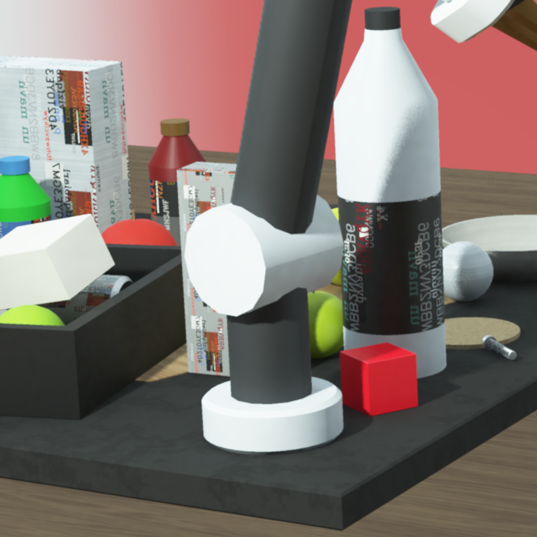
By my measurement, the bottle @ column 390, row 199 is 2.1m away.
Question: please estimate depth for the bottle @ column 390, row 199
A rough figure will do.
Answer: 2.1m

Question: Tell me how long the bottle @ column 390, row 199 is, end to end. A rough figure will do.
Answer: 0.3m

